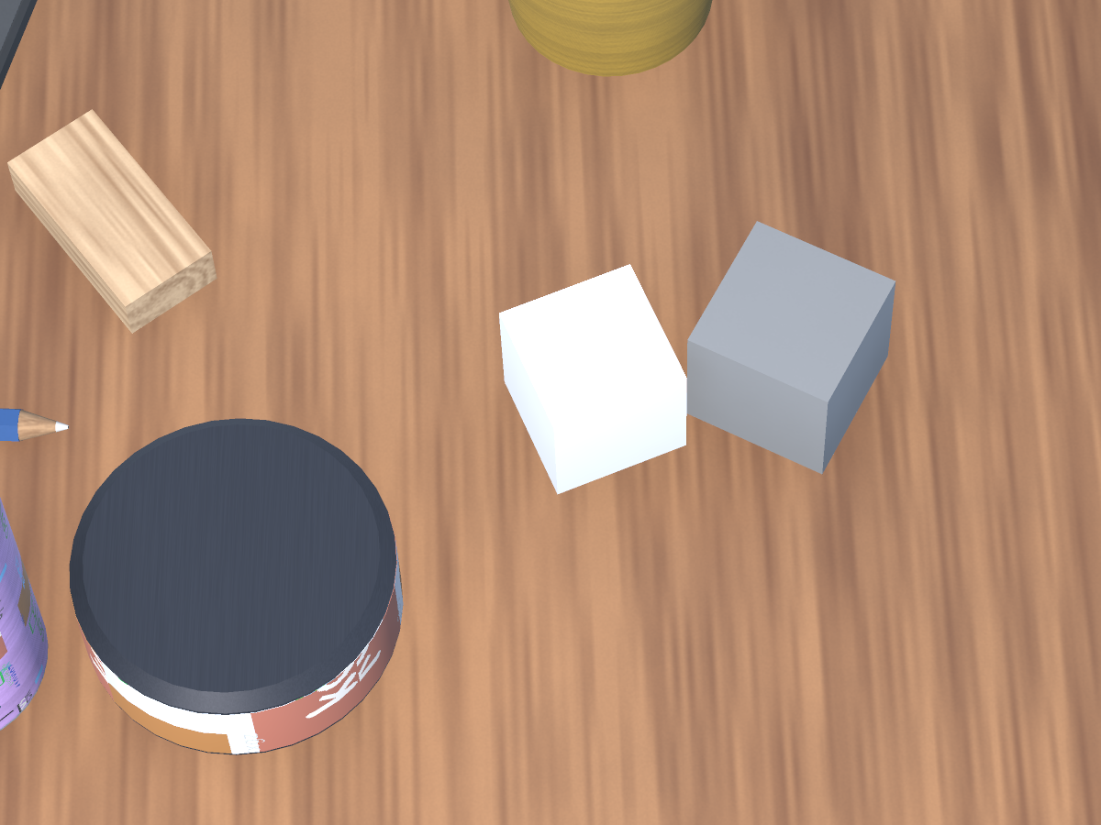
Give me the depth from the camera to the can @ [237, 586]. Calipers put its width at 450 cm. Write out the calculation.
450 cm can't be right, so I'll go by the picture.
Actual size ≈ 8.4 cm
Edge pixels: (79, 626), (396, 547)
Size in pixels = √((396 - 79)² + (626 - 547)²) = 327 px
Focal length ≈ 3750 px
Distance = focal length · actual size / size in pixels = 3750 · 8.4 / 327 = 96.3 cm
